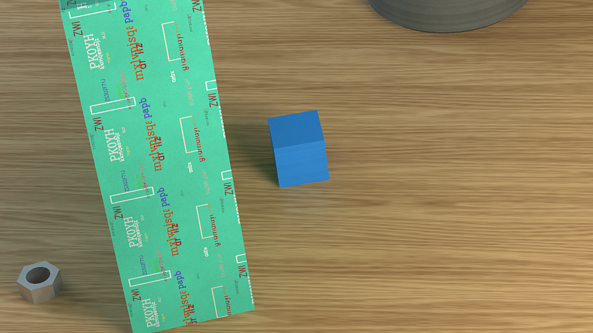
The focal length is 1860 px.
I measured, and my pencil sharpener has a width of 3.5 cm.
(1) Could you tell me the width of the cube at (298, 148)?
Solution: 2.8 cm
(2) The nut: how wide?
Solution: 2.2 cm
